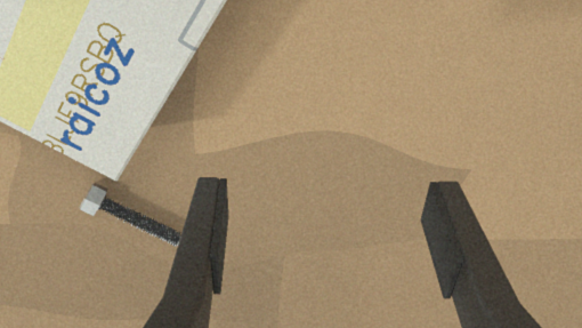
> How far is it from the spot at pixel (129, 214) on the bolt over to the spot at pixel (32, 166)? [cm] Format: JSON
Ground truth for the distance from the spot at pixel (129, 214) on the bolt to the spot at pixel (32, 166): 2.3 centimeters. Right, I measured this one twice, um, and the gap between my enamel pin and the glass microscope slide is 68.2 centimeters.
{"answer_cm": 2.3}
